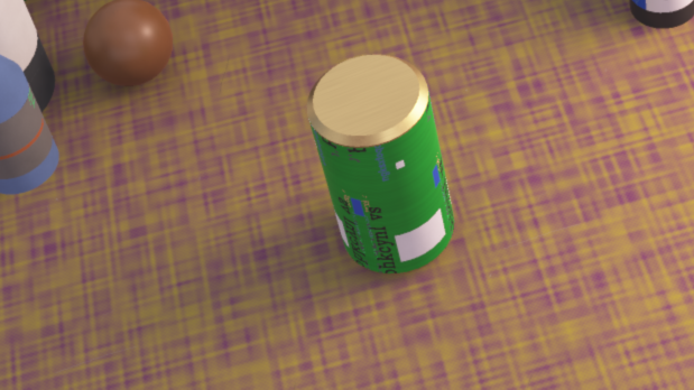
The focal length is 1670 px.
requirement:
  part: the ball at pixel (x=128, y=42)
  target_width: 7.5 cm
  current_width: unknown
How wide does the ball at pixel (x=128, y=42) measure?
5.5 cm
